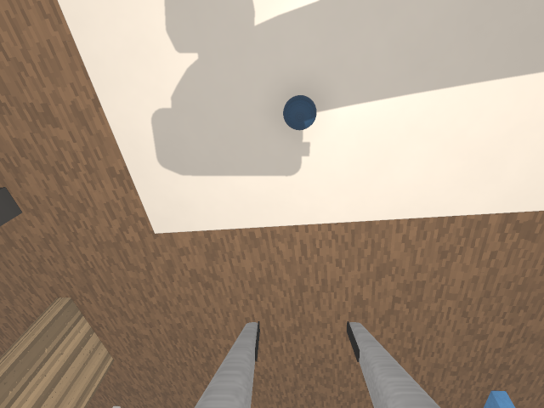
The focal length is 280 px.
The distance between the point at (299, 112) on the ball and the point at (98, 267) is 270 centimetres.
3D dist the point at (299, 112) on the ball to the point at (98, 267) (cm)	270
